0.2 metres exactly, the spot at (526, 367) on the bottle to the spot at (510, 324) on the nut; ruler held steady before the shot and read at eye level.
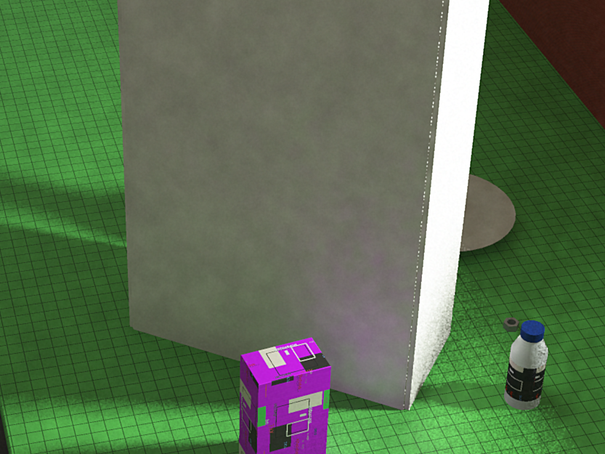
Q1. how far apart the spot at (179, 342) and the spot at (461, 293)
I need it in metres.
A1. ~0.4 metres

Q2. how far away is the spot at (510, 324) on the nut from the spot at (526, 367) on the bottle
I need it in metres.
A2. 0.2 metres

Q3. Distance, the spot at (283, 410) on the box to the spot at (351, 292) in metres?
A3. ~0.2 metres

